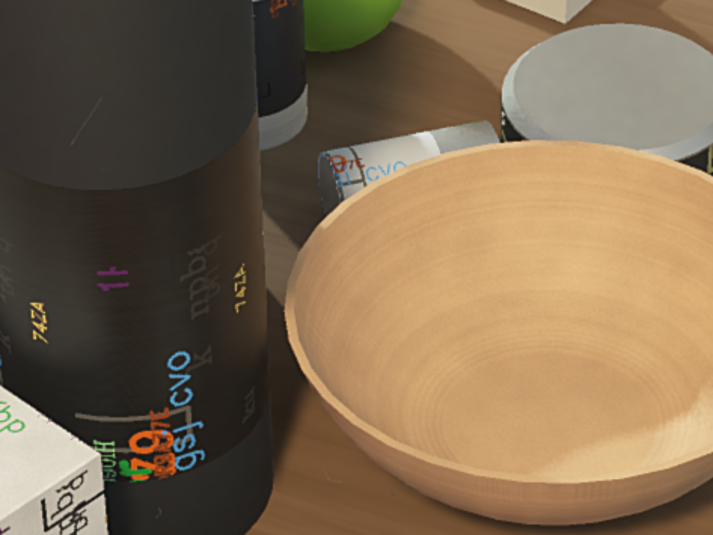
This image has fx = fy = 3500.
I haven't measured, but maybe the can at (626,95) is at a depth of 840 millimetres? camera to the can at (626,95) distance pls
1250 millimetres
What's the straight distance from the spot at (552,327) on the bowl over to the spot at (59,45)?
271 millimetres
